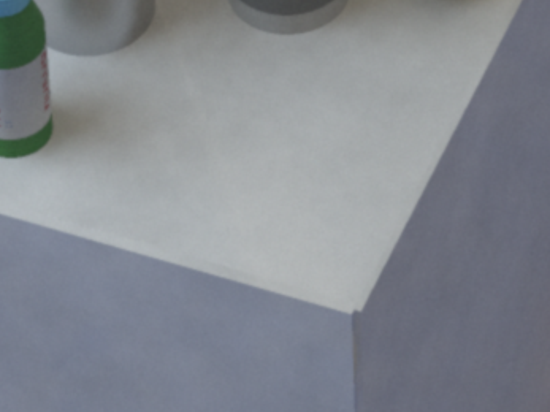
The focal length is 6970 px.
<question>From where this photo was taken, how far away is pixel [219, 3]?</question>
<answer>3.75 meters.</answer>
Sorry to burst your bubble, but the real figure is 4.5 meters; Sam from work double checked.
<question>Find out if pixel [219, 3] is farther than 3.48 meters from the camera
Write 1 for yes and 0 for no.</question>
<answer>1</answer>
